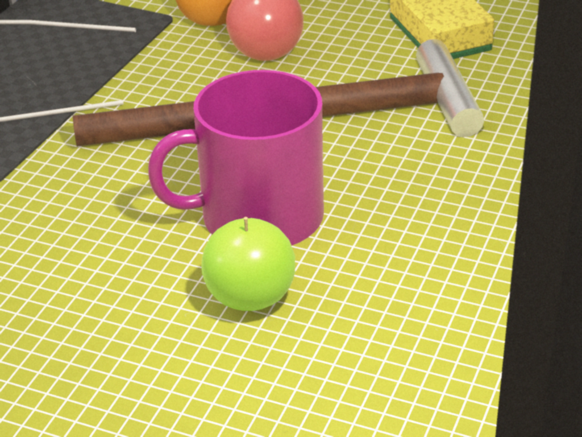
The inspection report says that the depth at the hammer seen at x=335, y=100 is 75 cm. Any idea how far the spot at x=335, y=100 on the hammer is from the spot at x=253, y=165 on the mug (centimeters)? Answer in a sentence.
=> It comes to 13.4 cm.
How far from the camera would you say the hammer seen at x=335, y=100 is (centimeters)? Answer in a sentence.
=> No need to estimate: it's 75 cm.
